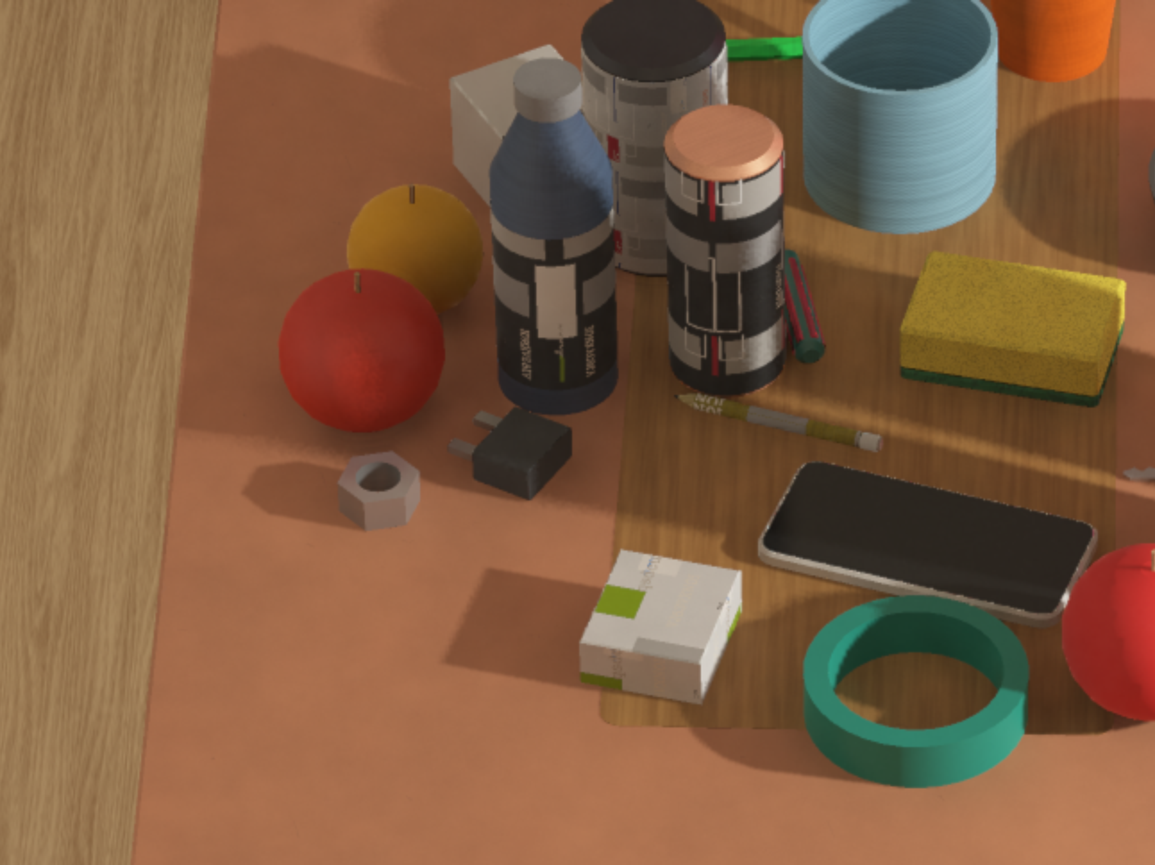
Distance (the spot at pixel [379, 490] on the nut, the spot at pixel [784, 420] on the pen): 0.6 ft.
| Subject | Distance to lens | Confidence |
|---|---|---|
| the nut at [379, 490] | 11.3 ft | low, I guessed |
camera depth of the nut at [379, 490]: 11.1 ft.
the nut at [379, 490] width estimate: 0.1 ft.
